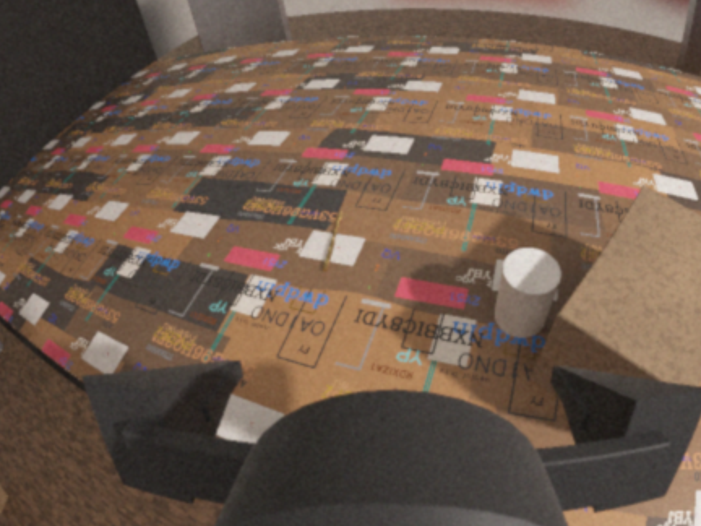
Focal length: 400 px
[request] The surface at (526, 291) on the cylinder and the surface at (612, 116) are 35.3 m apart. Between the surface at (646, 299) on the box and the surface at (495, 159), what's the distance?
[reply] 24 cm
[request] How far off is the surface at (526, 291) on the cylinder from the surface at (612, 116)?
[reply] 35.3 m can't be right. It looks like about 35.3 cm.
